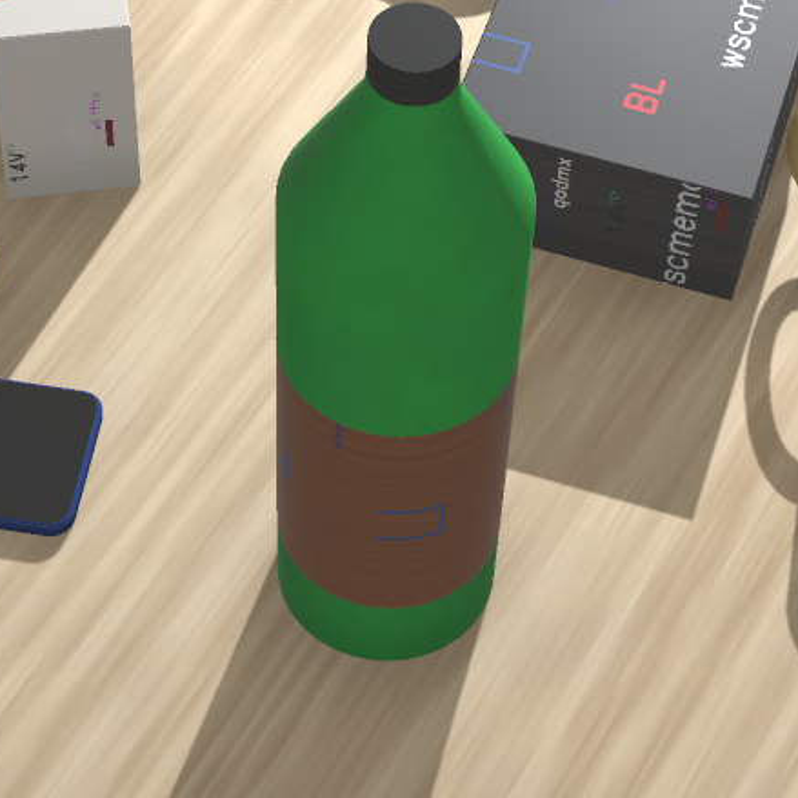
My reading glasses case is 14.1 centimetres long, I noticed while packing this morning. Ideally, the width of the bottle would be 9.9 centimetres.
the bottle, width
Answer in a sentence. Edge to edge, the bottle spans 8.5 centimetres.
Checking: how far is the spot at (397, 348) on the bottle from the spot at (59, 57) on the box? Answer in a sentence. Measured in 3D, the distance from the spot at (397, 348) on the bottle to the spot at (59, 57) on the box is 29.9 centimetres.
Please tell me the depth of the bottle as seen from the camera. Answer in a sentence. Measured from the camera, the bottle is 90.6 centimetres away.
